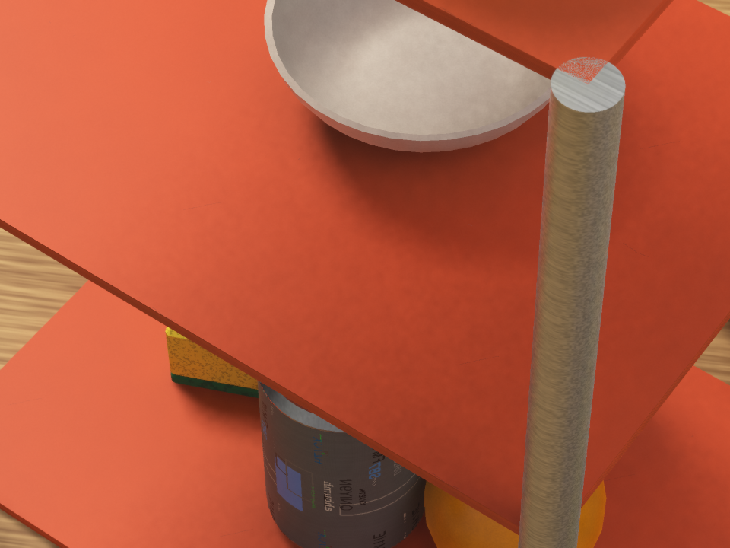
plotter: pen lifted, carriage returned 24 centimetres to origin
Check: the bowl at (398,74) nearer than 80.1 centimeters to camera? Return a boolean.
False
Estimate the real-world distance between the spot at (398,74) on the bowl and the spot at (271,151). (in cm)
It comes to 6.1 centimeters.
